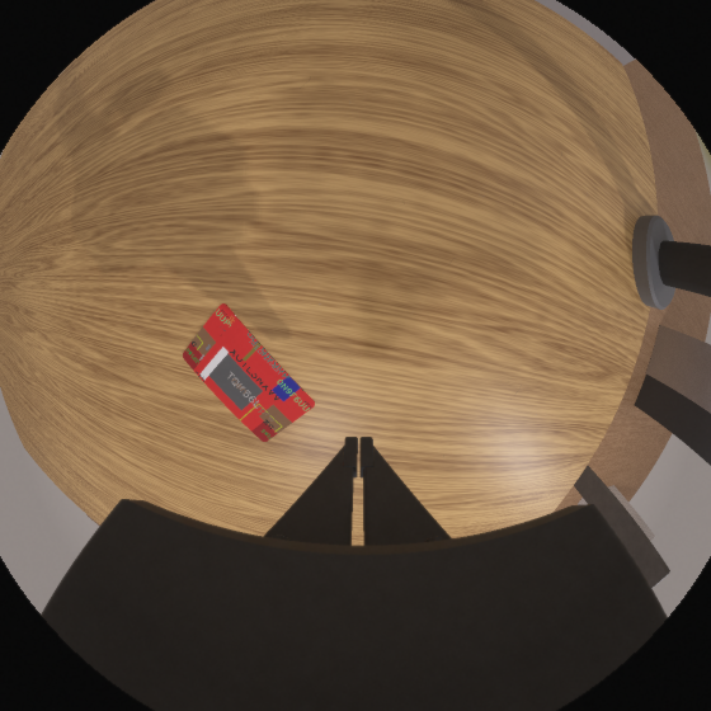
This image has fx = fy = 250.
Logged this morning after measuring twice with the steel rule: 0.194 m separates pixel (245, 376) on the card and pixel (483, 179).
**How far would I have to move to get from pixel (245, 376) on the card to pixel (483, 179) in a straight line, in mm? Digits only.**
194

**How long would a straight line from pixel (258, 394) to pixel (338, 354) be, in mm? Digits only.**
61

